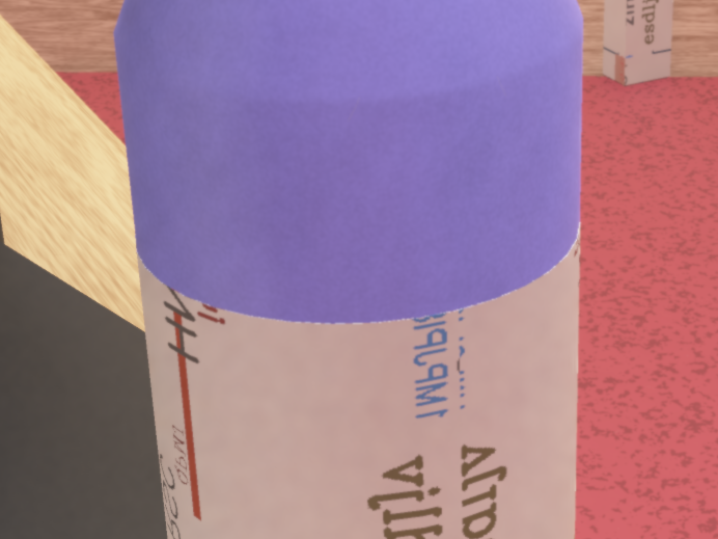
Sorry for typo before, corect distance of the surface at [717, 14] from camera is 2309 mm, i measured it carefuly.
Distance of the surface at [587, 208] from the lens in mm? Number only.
1964
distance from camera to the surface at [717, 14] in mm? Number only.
2309
